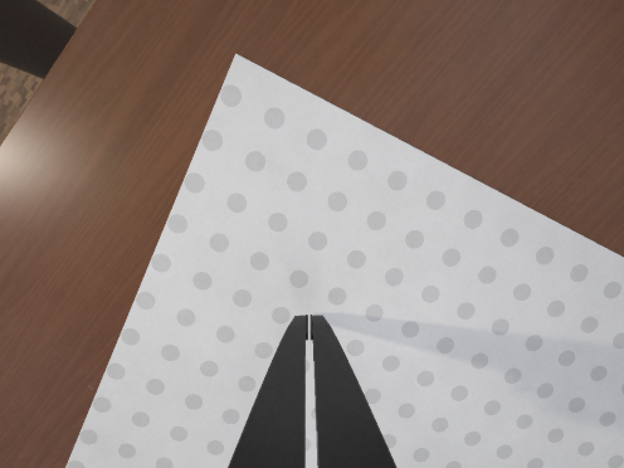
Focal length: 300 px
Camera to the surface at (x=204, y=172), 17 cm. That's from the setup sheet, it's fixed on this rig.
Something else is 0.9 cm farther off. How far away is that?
17.9 cm
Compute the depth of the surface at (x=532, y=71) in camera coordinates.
16.5 cm
